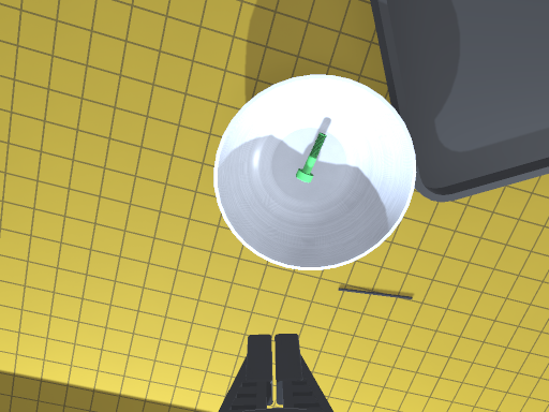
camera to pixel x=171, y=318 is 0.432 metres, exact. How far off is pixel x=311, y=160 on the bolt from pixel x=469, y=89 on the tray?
approx. 0.141 metres
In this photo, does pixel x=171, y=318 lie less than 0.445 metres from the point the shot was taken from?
yes
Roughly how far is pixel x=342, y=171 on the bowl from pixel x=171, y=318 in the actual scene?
approx. 0.216 metres
